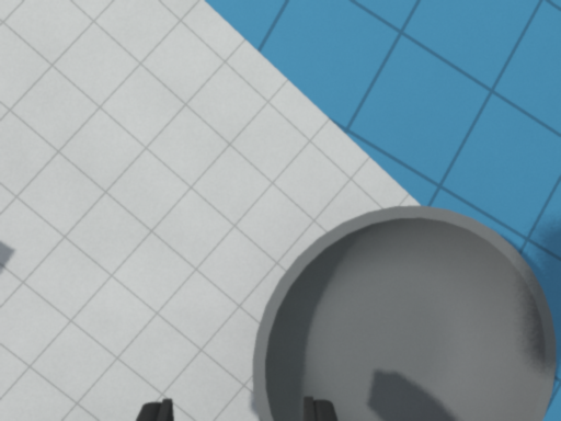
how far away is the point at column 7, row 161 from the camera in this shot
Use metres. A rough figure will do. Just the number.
0.13
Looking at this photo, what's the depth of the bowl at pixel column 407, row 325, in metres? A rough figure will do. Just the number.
0.15
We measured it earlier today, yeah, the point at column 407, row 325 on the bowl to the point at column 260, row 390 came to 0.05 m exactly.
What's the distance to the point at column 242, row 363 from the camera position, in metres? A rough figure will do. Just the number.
0.15
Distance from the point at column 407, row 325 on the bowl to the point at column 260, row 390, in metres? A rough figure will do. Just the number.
0.05
